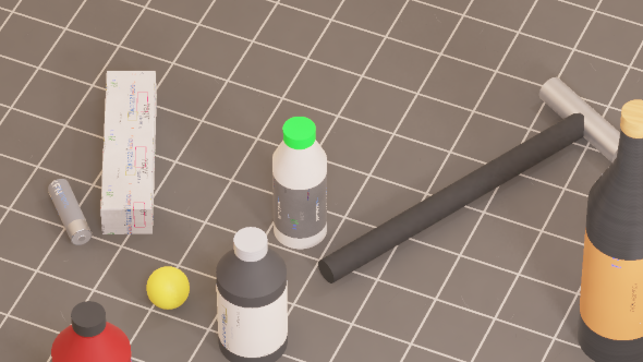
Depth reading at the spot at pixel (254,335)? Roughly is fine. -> approx. 326 centimetres
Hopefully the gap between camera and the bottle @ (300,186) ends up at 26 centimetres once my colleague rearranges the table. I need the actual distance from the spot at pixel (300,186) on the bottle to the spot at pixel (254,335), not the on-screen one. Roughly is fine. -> approx. 16 centimetres
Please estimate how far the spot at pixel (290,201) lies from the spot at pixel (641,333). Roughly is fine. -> approx. 35 centimetres
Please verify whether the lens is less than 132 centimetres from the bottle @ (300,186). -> no
